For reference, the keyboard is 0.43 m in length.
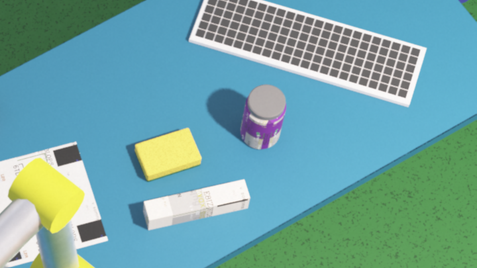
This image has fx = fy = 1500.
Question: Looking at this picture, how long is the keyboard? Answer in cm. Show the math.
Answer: True span = 43.0 cm (given)
So the length is 43.0 cm.
